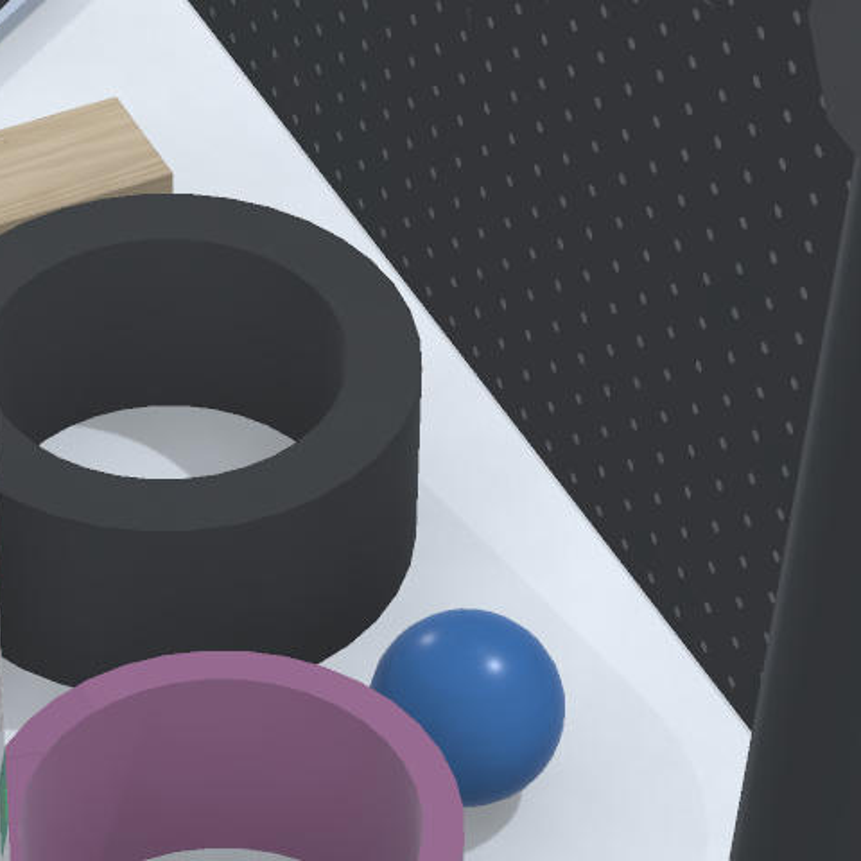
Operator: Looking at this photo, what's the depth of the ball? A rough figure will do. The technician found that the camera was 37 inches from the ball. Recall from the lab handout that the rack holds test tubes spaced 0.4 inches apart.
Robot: 37 inches
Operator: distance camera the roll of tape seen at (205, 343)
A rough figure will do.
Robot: 41 inches
